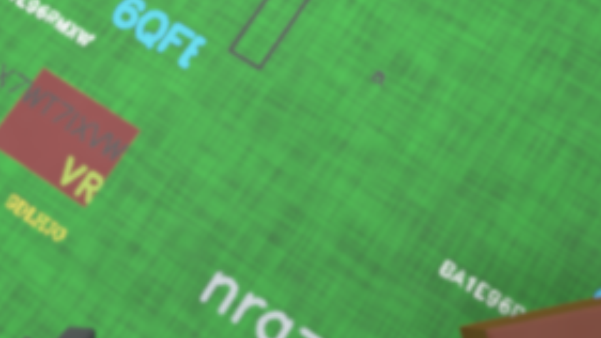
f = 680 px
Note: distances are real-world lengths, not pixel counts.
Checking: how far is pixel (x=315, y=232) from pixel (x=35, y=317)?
11 cm
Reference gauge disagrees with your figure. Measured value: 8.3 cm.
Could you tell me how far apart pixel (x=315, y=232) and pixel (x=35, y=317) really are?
8.3 cm
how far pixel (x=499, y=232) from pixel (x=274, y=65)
8.3 cm
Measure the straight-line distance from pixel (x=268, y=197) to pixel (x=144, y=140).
4.1 cm
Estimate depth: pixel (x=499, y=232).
19.8 cm
